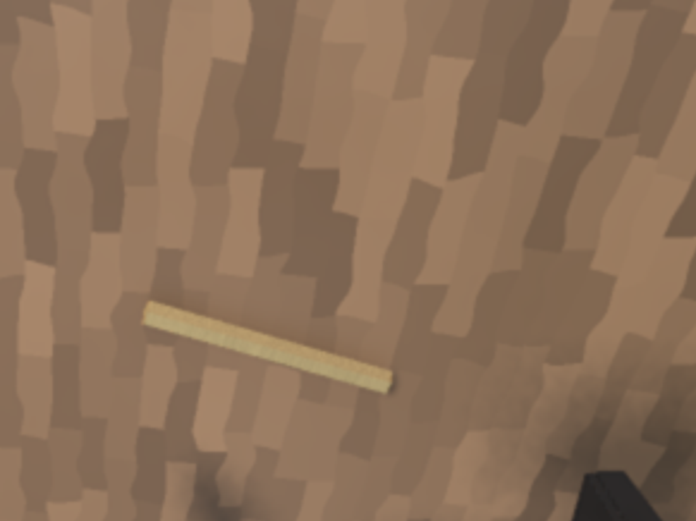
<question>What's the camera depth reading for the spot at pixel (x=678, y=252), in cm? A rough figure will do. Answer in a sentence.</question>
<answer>In camera coordinates, the spot at pixel (x=678, y=252) has a depth of 23 cm.</answer>
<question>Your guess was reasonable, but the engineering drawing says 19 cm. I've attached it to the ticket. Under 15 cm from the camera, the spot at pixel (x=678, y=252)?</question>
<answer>no</answer>
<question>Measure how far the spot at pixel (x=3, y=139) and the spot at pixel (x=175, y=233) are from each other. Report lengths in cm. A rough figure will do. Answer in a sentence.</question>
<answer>A straight line from the spot at pixel (x=3, y=139) to the spot at pixel (x=175, y=233) would be 4 cm long.</answer>
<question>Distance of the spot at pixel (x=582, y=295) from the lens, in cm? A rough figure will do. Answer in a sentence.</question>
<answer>The scene depth at the spot at pixel (x=582, y=295) is 19 cm.</answer>
